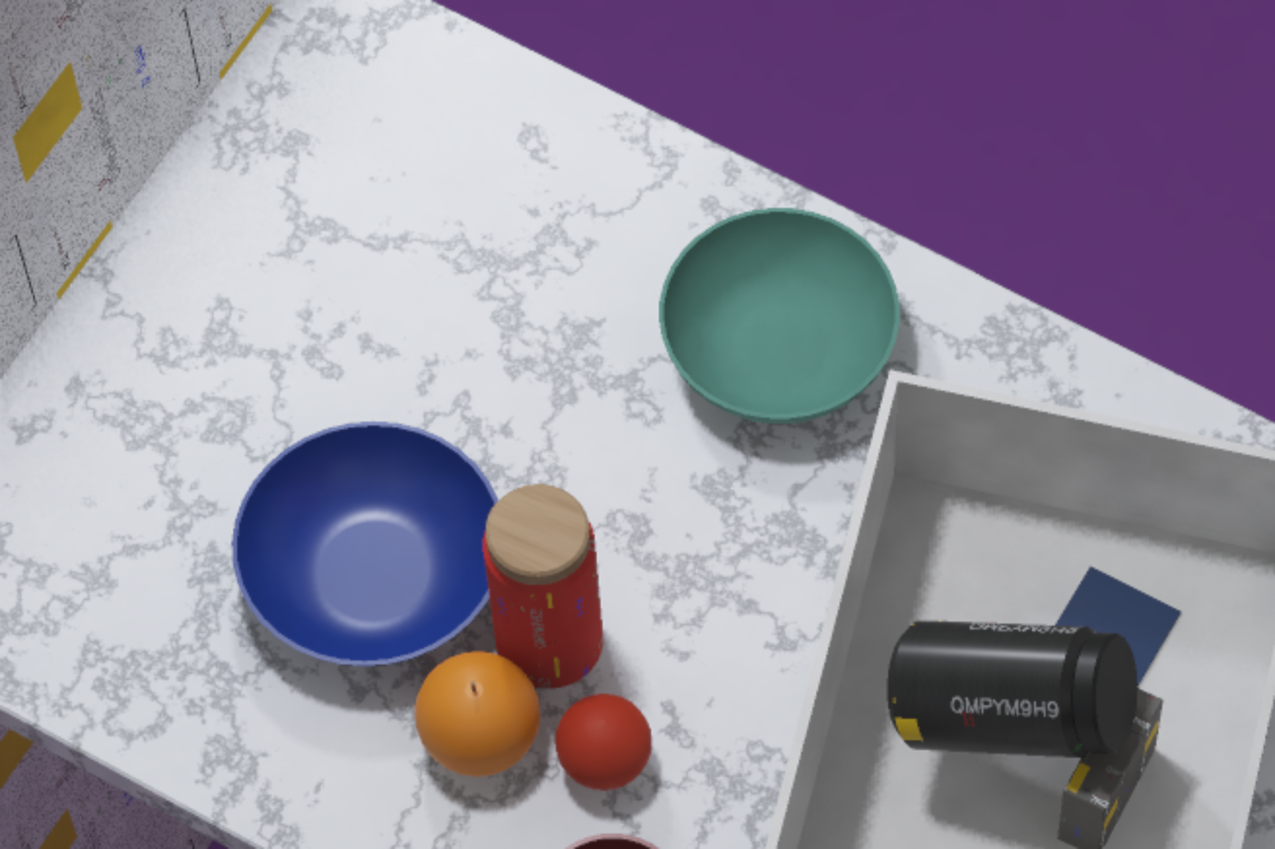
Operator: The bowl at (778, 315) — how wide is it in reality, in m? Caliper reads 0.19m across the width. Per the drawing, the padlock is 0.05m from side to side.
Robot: 0.19
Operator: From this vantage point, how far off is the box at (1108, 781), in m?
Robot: 3.67
